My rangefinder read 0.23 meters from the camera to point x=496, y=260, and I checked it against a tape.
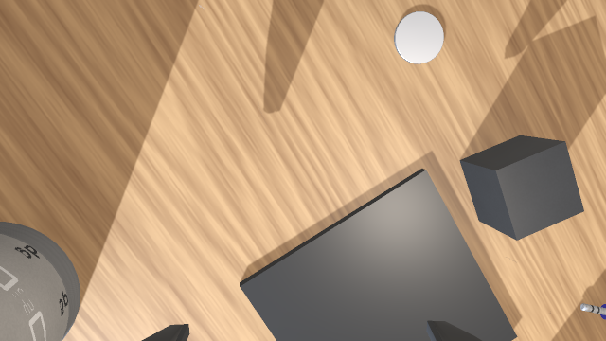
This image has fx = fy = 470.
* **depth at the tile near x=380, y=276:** 0.217 meters
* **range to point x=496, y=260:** 0.23 meters
